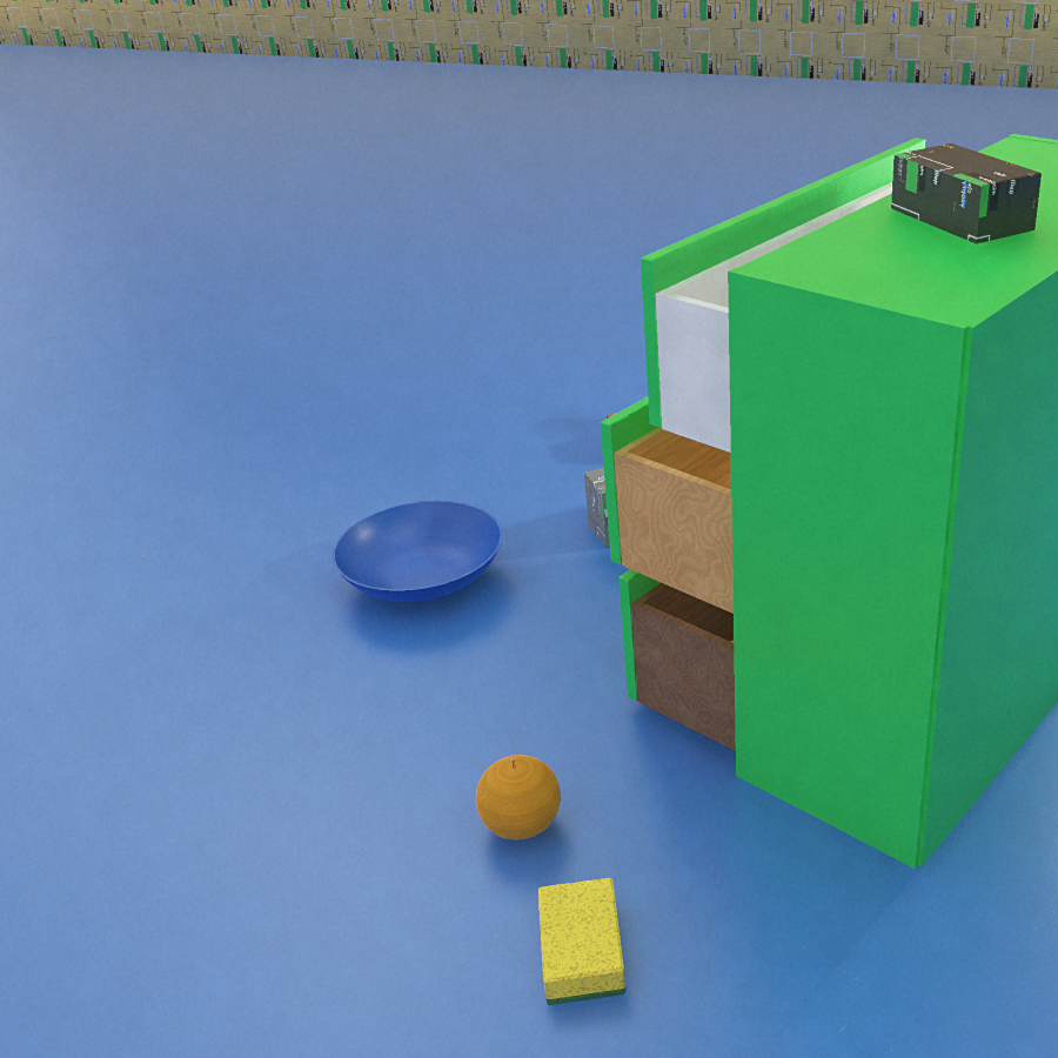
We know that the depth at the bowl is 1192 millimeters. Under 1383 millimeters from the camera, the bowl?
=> yes
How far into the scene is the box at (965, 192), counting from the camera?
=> 731 millimeters
